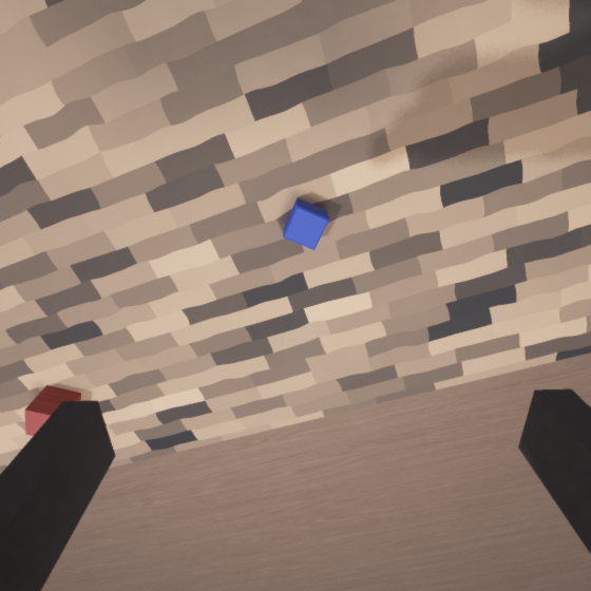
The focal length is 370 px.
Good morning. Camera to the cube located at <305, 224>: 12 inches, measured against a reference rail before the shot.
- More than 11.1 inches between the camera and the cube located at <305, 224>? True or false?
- true
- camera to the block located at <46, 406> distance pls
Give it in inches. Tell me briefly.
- The camera sees the block located at <46, 406> at a depth of 15.9 inches.
